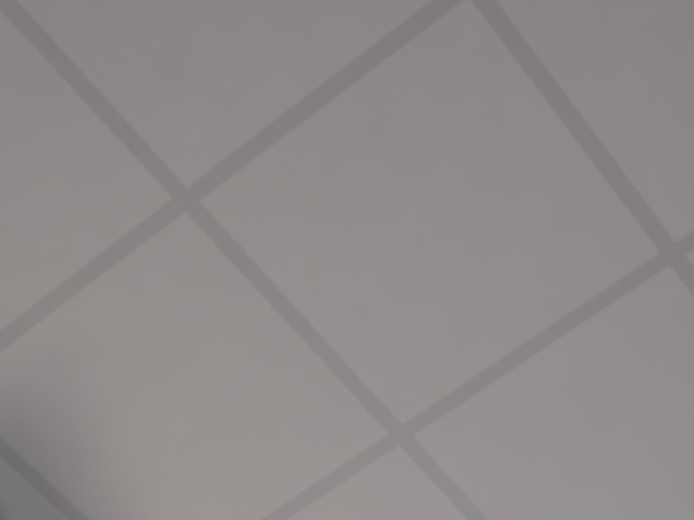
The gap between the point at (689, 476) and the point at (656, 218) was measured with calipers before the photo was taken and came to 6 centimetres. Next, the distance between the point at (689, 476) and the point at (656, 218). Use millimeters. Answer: 60 millimetres
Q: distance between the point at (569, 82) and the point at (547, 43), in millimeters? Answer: approx. 8 millimetres
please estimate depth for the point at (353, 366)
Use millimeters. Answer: approx. 271 millimetres
